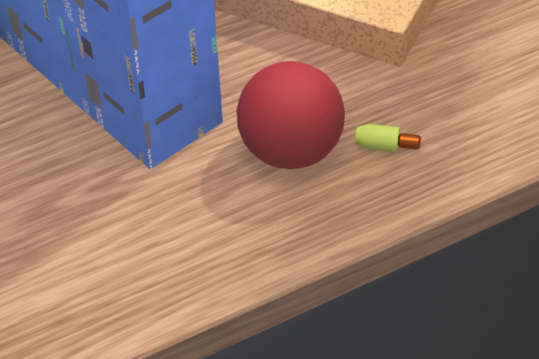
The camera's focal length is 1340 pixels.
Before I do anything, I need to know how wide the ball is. 0.064 m
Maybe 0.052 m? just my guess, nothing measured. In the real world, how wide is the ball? 0.064 m
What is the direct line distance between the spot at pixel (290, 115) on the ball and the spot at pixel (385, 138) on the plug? 0.074 m
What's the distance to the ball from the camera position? 0.775 m
